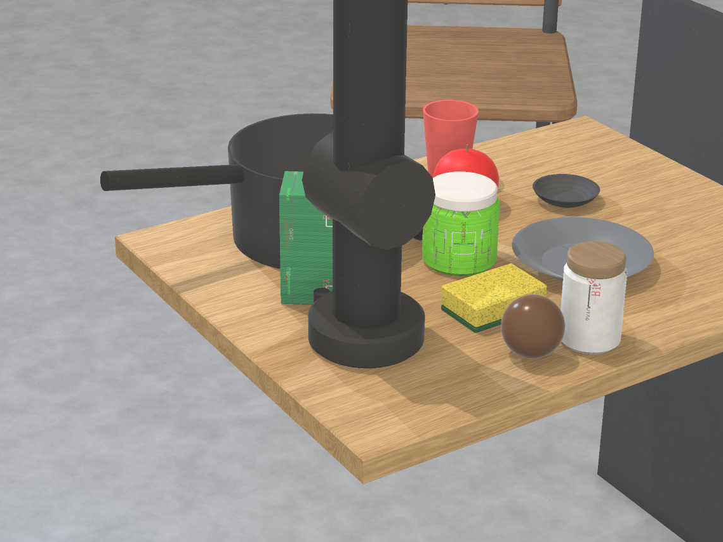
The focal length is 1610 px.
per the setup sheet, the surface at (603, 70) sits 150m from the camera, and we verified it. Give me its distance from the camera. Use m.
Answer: 150m can't be right. It looks like about 4.27m.
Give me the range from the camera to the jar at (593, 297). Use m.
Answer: 1.64m
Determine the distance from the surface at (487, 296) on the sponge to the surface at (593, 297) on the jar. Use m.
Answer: 0.13m
